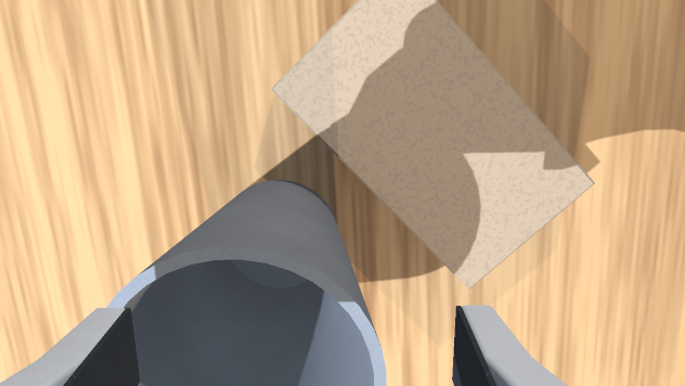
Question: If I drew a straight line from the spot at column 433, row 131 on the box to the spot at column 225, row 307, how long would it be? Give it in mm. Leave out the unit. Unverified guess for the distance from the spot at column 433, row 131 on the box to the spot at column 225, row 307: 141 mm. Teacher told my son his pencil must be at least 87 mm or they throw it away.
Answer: 101

